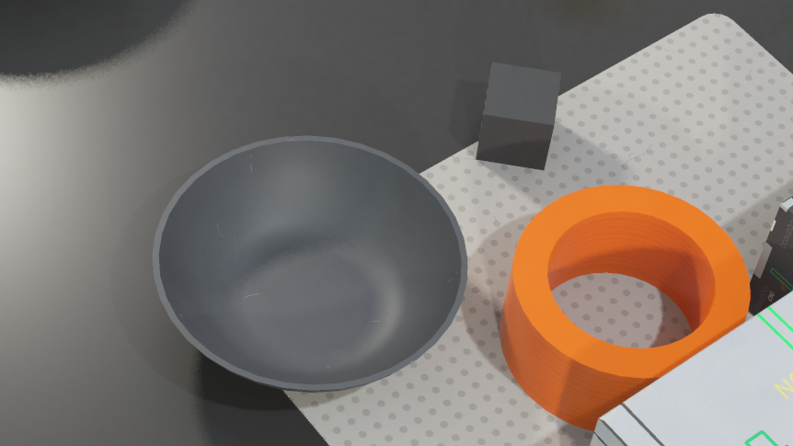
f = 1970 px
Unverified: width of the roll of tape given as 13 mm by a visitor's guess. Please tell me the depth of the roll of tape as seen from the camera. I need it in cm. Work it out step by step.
Actual span ≈ 11.5 cm
Opposite edges: (507, 363), (709, 218)
Span in pixels = sqrt((709 - 507)^2 + (363 - 218)^2) = 249 px
Distance = focal length * actual span / span in pixels = 1970 * 11.5 / 249 = 91.0 cm
